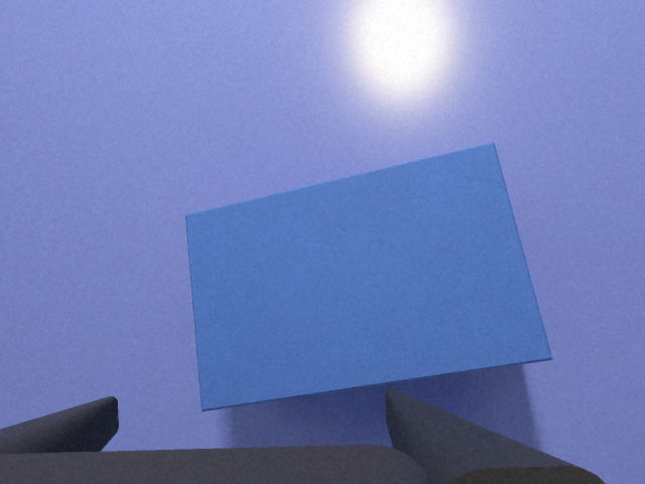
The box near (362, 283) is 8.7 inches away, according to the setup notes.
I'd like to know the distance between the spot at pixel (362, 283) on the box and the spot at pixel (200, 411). Straight line: 6.4 inches.
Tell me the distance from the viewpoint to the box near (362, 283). 8.7 inches from the camera.
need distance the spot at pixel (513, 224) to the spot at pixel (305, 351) It comes to 4.3 inches.
